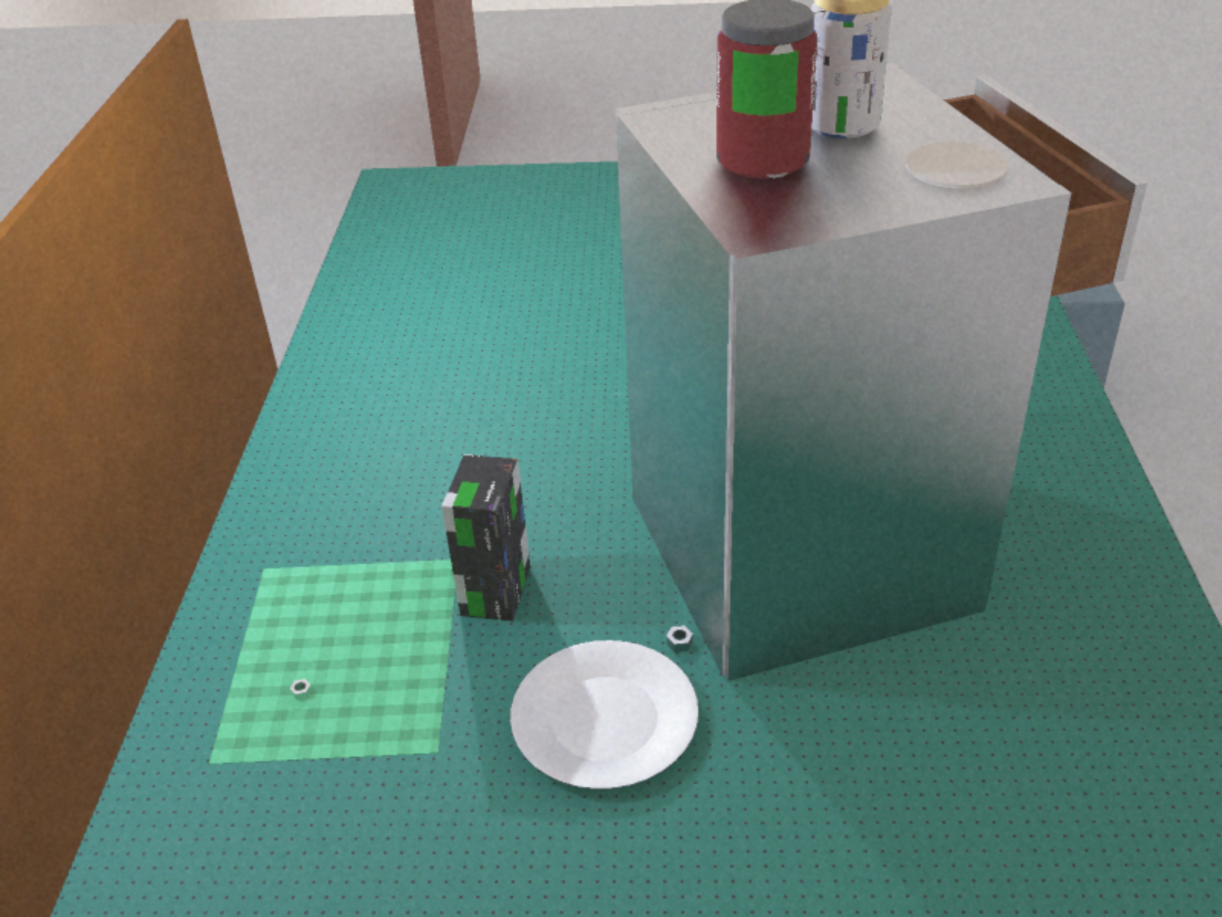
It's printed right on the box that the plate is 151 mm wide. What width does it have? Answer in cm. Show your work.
Physical size = 15.1 cm, as given
There's nothing to calculate: the width is 15.1 cm.
